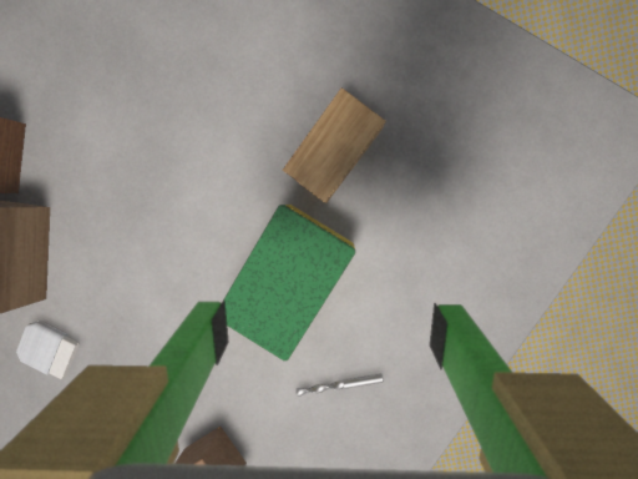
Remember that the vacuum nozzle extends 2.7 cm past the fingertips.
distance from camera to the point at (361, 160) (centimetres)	24.1
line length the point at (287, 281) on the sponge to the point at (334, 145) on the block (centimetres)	9.1
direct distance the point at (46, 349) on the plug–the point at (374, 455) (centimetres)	26.5
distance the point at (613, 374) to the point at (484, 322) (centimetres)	104.5
